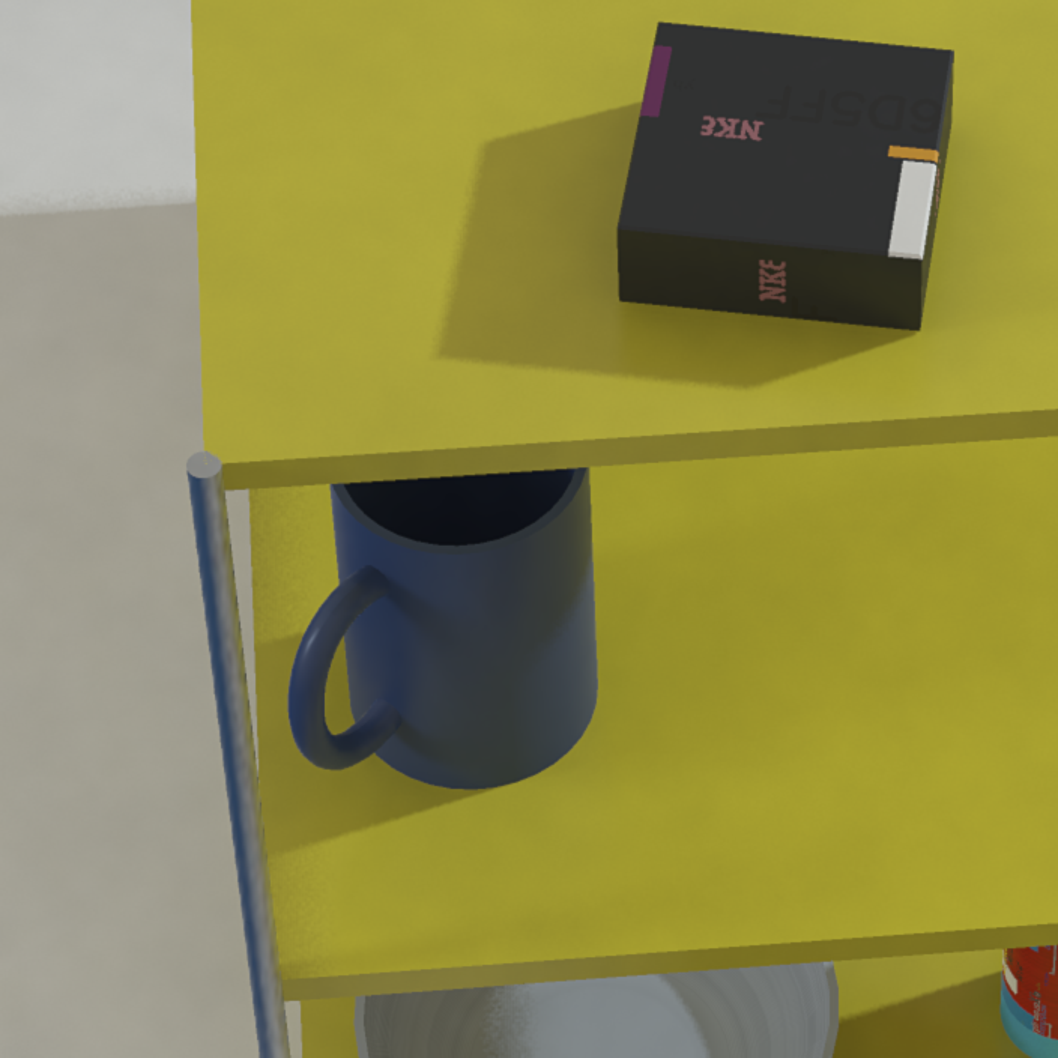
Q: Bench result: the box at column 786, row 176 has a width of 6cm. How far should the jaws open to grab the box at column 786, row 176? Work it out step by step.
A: Physical size = 6.0 cm (from the question)
Answer: 6.0 cm
